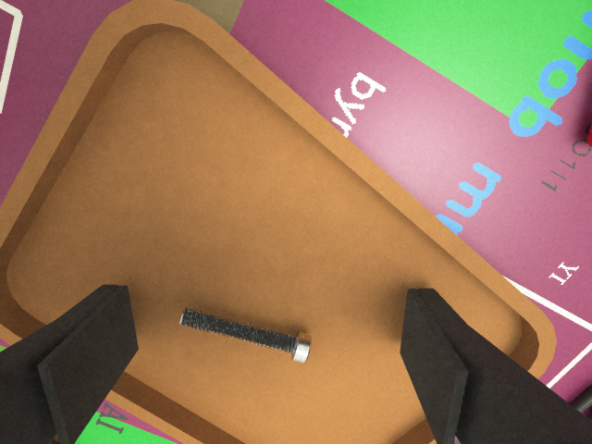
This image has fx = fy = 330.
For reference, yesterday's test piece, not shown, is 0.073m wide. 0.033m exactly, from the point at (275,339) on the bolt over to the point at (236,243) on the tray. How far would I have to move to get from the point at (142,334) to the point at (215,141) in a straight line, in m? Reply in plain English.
0.071m
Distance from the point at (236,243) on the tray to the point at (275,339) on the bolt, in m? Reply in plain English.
I get 0.033m.
